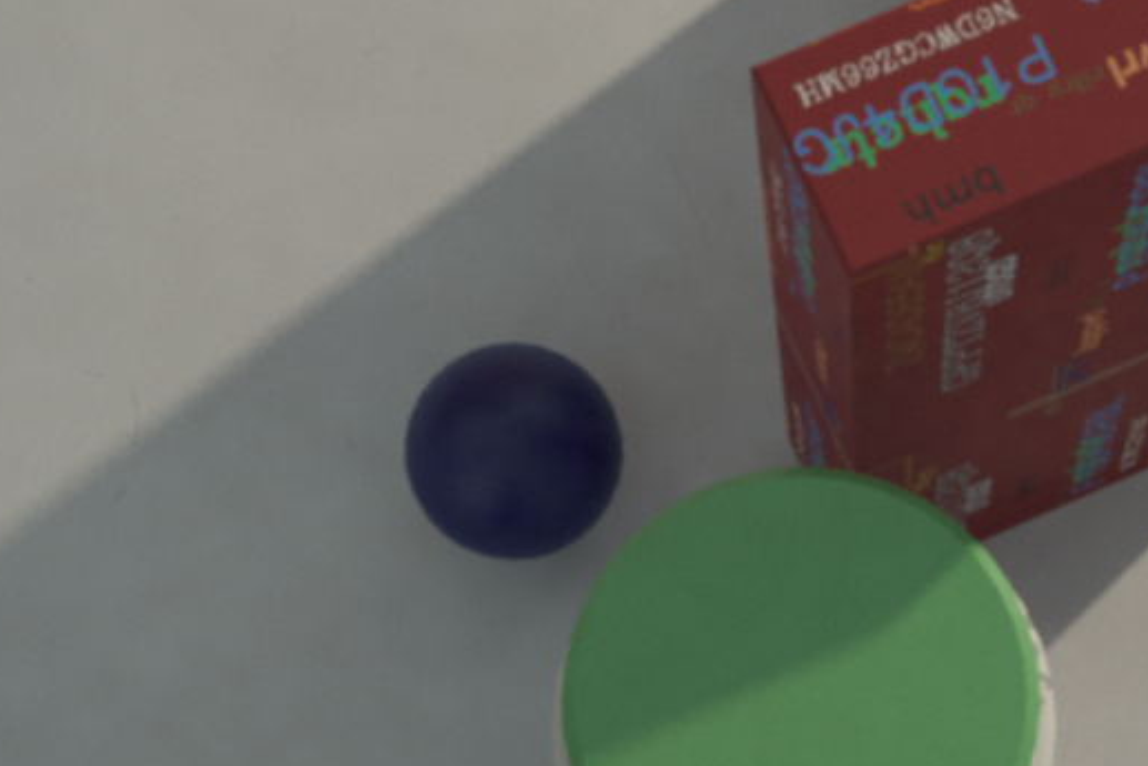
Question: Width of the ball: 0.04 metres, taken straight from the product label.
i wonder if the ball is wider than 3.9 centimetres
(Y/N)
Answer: Y

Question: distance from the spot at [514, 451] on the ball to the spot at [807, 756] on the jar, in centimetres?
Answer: 14.3 centimetres

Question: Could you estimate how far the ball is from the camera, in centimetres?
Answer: 58.9 centimetres

